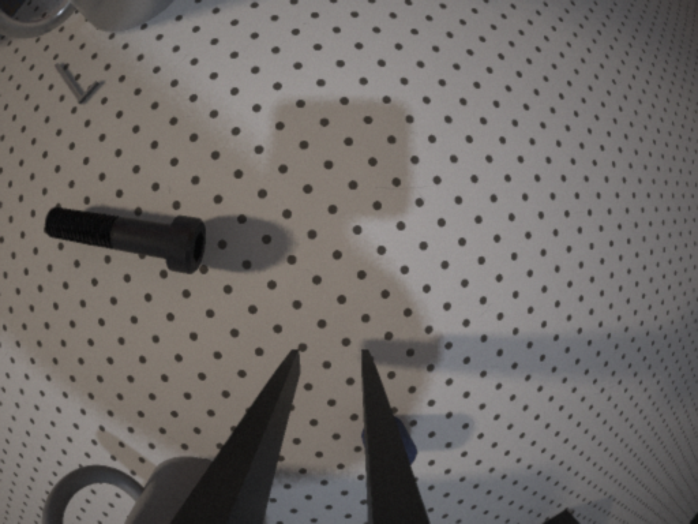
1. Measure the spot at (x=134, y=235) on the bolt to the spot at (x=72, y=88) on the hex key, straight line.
10.3 centimeters
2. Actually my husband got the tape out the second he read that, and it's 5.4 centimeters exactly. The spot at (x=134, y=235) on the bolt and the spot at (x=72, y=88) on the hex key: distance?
5.4 centimeters
